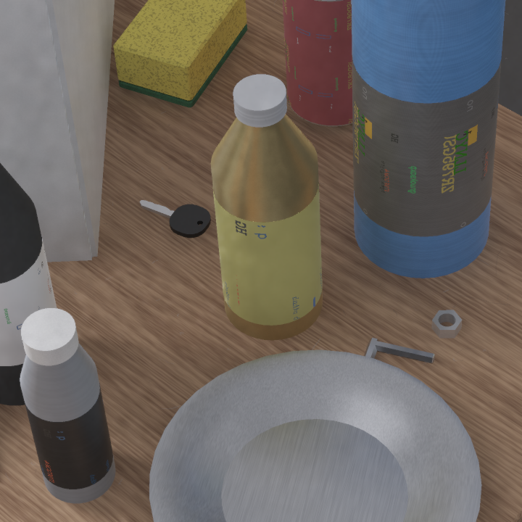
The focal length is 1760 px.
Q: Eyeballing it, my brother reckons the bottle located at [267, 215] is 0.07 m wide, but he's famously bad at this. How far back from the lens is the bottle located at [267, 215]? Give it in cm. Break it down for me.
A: Actual size: about 6.2 cm
Endpoints: (215, 209), (319, 205)
Size in the image = sqrt((319 - 215)^2 + (209 - 205)^2) = 104 px
Depth = focal length * actual size / size in the image = 1760 * 6.2 / 104 = 104.9 cm
